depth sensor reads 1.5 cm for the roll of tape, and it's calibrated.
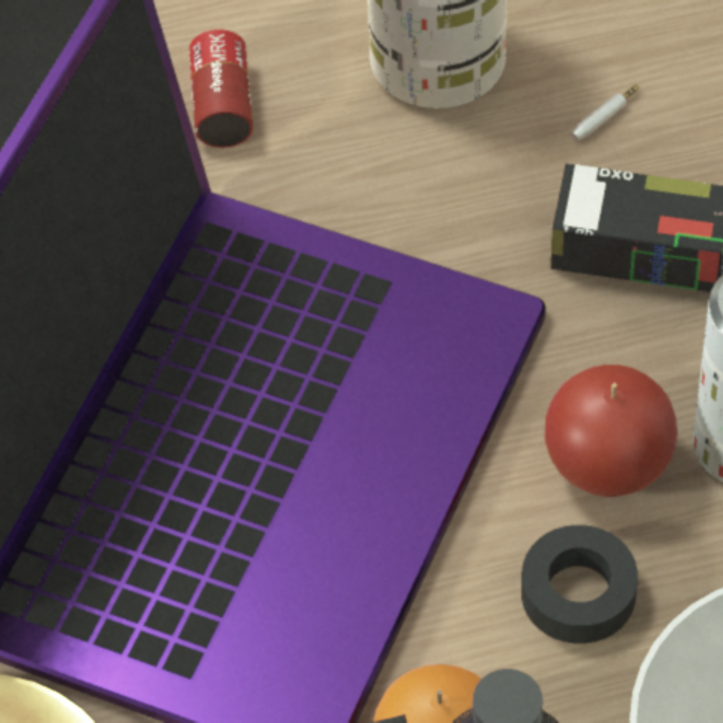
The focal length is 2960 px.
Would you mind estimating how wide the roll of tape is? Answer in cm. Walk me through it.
1.5 cm can't be right, so I'll go by the picture.
Depth ≈ 149.9 cm
Opposite edges: (521, 583), (636, 583)
Size in pixels = 636 - 521 = 115 px
Actual size = depth × size in pixels / focal length = 149.9 × 115 / 2960 = 5.8 cm
